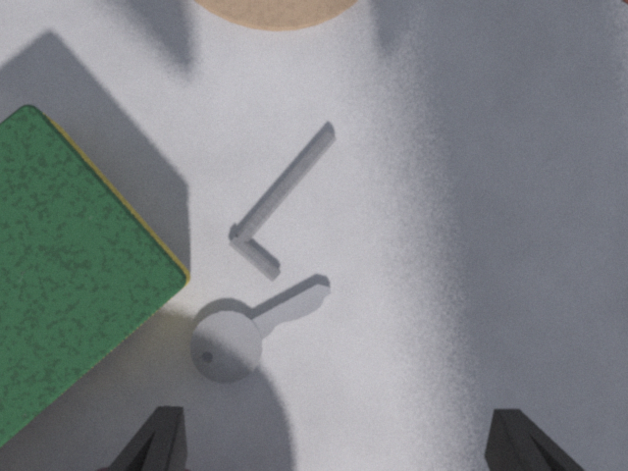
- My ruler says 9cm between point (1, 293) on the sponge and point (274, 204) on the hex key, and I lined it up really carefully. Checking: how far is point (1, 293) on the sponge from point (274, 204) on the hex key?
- 9cm
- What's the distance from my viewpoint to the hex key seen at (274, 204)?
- 20cm
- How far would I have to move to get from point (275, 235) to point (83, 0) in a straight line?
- 11cm
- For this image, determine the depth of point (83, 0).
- 20cm
